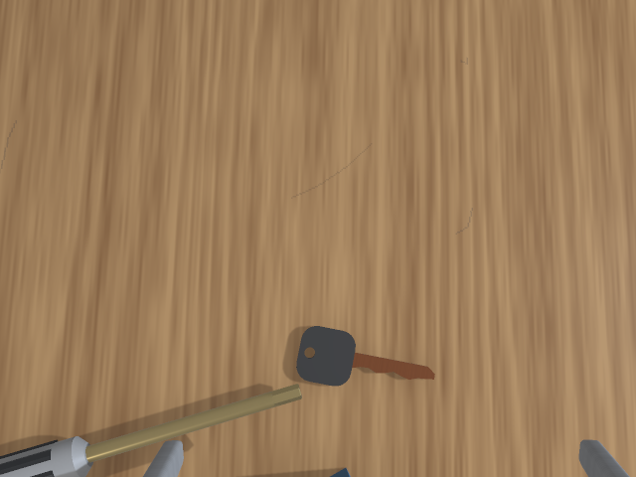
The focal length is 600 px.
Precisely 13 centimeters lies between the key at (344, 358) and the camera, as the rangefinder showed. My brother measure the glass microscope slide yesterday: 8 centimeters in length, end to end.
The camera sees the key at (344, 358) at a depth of 13 centimeters.
